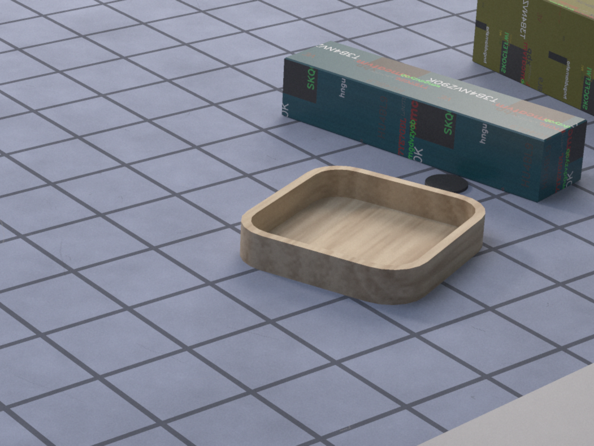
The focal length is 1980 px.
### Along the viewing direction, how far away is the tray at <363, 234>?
105 centimeters

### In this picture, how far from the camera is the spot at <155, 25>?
135 centimeters

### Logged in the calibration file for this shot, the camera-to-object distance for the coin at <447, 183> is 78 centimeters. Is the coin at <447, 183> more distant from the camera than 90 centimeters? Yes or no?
no

